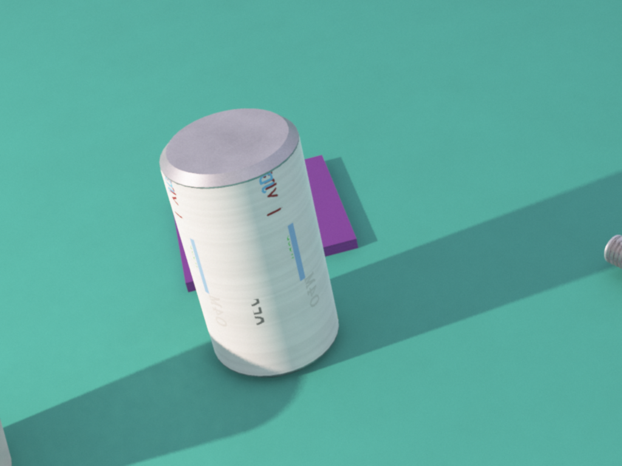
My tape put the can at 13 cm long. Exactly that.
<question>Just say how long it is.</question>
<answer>13 cm</answer>
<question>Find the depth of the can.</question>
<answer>51.3 cm</answer>
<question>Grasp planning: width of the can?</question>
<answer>6.3 cm</answer>
